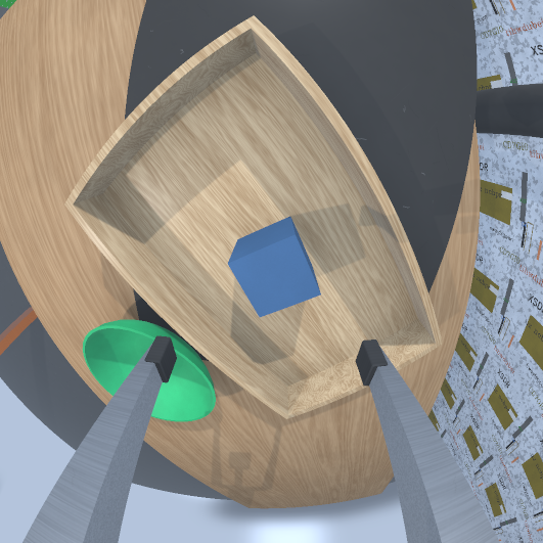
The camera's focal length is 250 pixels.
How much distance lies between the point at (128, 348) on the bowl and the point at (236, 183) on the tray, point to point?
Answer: My estimate is 22.4 cm.
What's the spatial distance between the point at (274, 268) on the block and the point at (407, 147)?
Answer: Around 14.1 cm.
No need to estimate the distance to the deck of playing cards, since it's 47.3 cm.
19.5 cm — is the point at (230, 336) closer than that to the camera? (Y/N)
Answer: N
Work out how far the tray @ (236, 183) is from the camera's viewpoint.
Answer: That's 17.1 cm.
